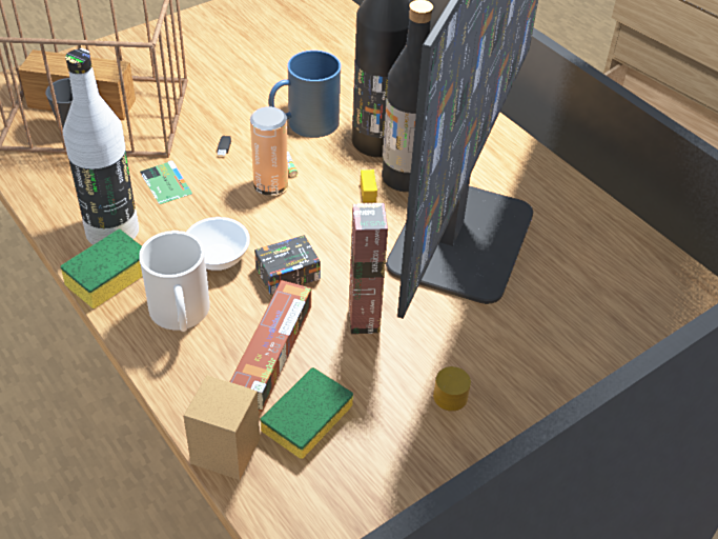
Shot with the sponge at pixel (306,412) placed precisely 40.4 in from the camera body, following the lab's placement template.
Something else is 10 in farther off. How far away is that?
50.4 in
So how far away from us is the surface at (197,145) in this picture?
53.3 in
